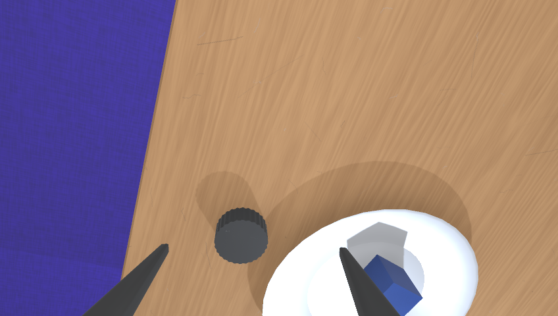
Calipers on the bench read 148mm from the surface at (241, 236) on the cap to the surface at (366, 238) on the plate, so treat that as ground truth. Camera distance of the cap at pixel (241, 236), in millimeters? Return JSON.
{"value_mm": 327}
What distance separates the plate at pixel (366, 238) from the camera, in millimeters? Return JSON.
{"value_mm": 365}
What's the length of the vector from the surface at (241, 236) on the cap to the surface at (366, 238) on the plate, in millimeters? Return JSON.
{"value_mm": 148}
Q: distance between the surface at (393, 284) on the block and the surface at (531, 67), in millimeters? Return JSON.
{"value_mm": 266}
